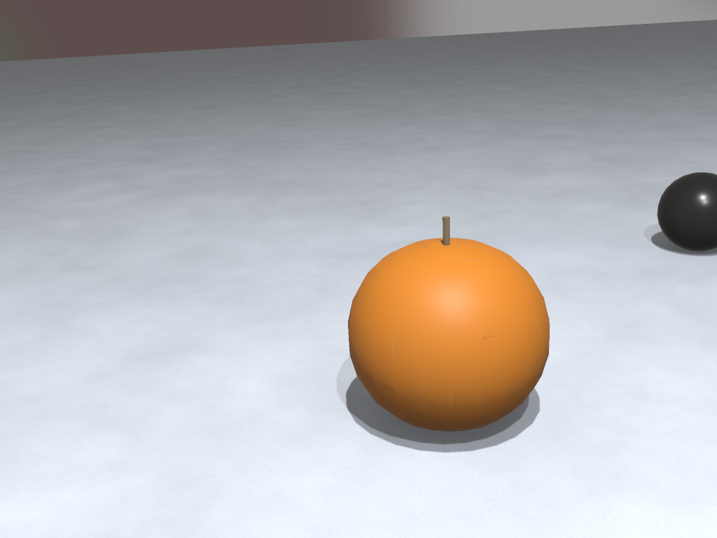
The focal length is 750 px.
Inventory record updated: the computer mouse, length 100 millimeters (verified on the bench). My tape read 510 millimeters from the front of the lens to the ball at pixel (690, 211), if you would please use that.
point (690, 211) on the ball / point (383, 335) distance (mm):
313
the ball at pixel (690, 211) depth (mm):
510
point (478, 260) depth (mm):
299
